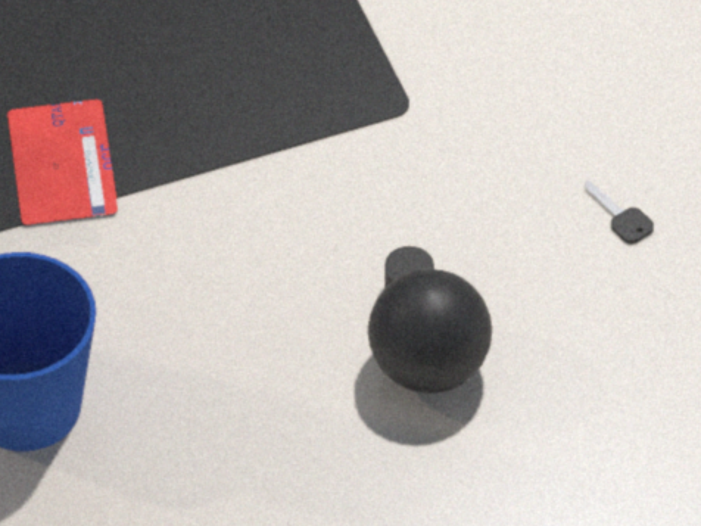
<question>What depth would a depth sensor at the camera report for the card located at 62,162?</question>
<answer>approximately 2.14 m</answer>
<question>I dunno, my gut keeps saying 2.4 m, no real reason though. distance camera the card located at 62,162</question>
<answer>approximately 2.14 m</answer>
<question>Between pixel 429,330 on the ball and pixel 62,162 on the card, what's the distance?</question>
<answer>approximately 0.27 m</answer>
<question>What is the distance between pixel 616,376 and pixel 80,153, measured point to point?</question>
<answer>approximately 0.34 m</answer>
